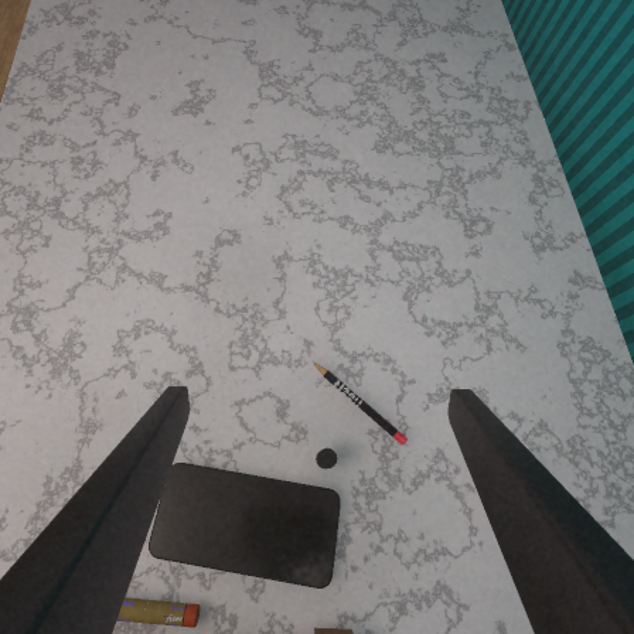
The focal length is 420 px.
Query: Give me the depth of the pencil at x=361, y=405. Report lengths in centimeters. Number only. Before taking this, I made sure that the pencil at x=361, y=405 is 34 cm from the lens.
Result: 34
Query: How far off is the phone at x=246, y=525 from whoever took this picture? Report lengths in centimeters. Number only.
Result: 30
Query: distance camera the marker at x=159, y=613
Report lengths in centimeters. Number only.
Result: 28
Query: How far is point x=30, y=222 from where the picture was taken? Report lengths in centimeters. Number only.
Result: 38
